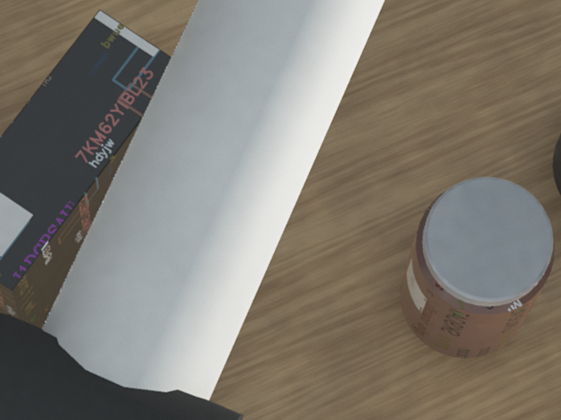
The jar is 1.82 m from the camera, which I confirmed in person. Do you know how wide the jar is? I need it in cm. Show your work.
Depth = 182.0 cm (given)
Edge pixels: (415, 236), (536, 297)
Span in the image = √((536 − 415)² + (297 − 236)²) = 136 px
Focal length ≈ 2390 px
Actual span = depth × span in the image / focal length = 182.0 × 136 / 2390 = 10.4 cm
